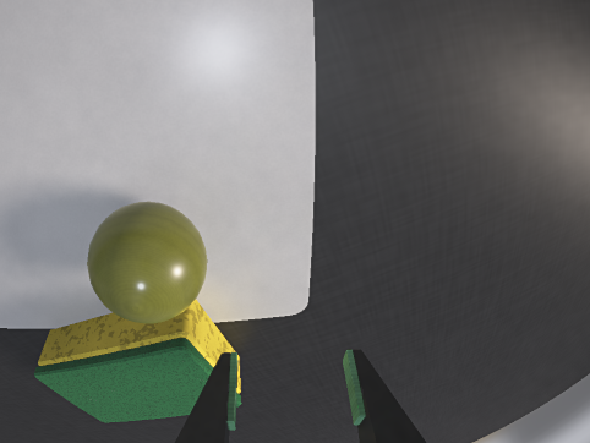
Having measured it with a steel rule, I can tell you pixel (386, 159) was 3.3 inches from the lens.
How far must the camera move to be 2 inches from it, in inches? 1.3
